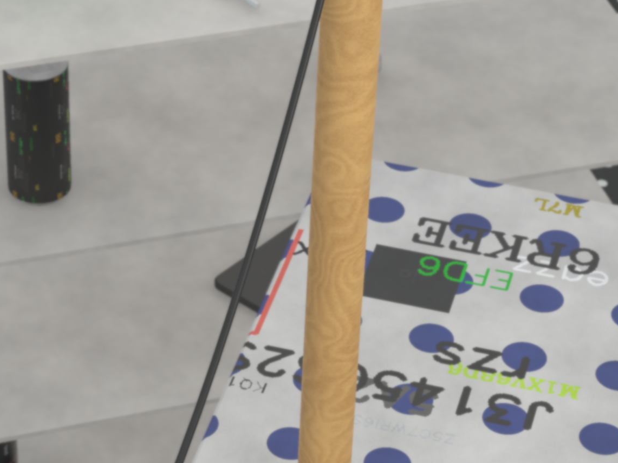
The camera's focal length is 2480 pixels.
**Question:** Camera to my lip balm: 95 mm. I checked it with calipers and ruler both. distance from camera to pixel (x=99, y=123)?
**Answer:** 2156 mm from the camera.

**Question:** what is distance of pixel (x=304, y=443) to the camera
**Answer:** That's 1243 mm.

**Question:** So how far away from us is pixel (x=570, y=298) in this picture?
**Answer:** Roughly 1490 mm from the viewpoint.

